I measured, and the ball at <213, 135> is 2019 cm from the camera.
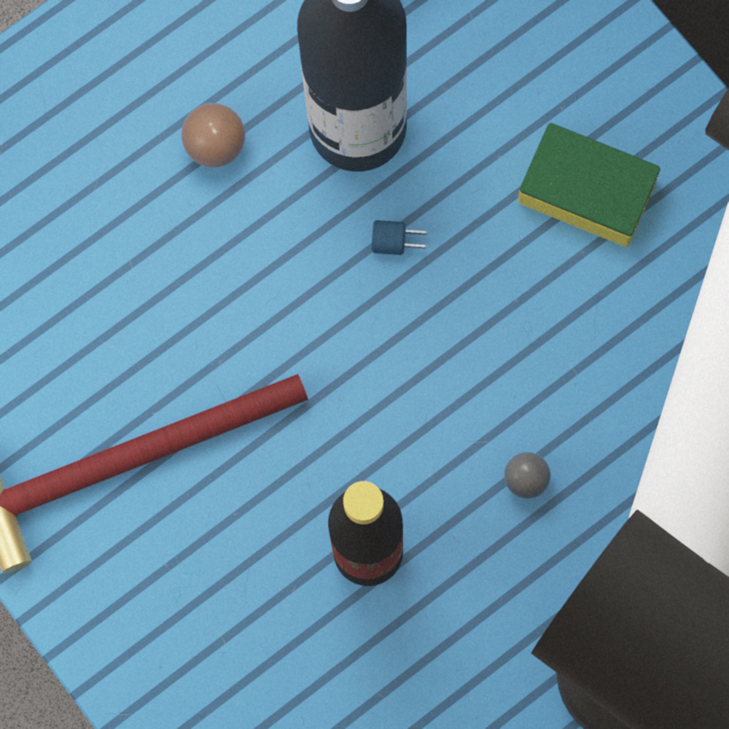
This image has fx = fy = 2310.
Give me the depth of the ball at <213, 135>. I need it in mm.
Roughly 2019 millimetres. The 2019 cm figure must have the wrong number or unit.
